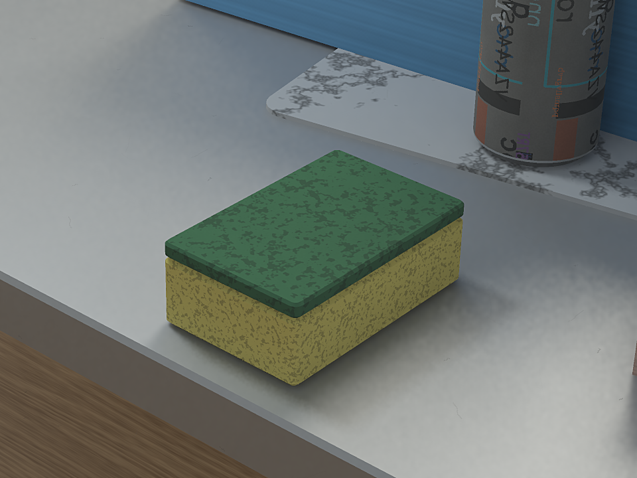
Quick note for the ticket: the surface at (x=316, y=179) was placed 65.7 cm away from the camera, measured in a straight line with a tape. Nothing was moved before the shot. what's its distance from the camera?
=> 65.7 cm
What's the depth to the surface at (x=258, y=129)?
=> 76.5 cm
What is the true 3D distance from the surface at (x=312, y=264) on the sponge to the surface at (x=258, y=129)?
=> 17.1 cm
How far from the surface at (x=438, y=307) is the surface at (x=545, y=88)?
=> 11.9 cm
